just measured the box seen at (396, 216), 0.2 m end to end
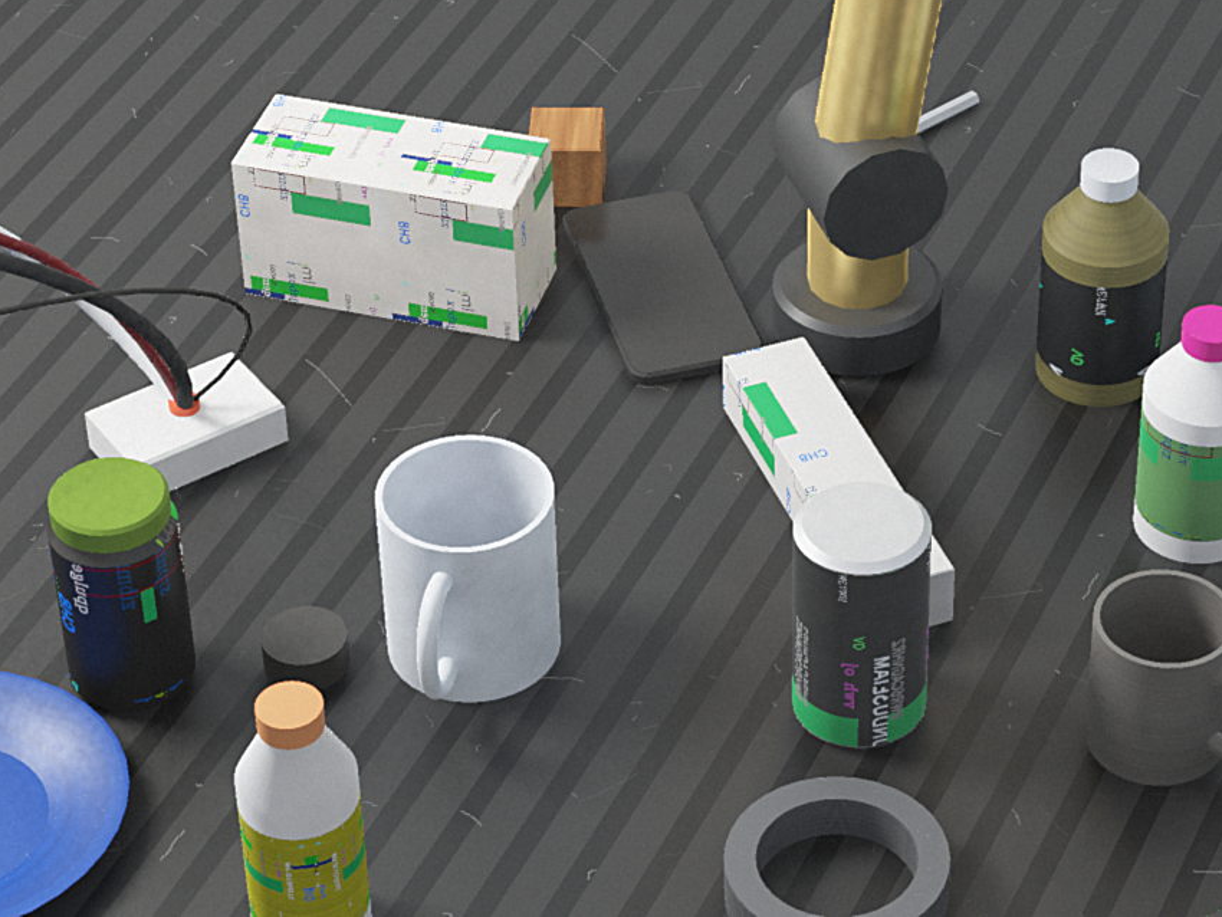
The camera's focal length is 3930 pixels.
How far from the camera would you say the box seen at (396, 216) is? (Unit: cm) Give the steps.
Actual size = 20.0 cm (your figure)
Edges: (234, 190), (553, 243)
Size in pixels = sqrt((553 - 234)**2 + (243 - 190)**2) = 323 px
Distance from the camera = focal length * actual size / size in pixels = 3930 * 20.0 / 323 = 243.3 cm
